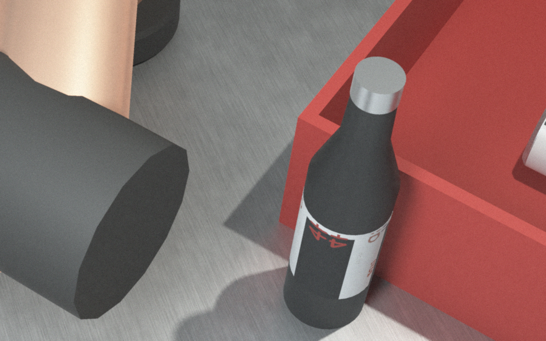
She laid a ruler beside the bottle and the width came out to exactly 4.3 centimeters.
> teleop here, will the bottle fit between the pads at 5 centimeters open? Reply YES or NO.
YES
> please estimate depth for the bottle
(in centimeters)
It's 52.1 centimeters away.
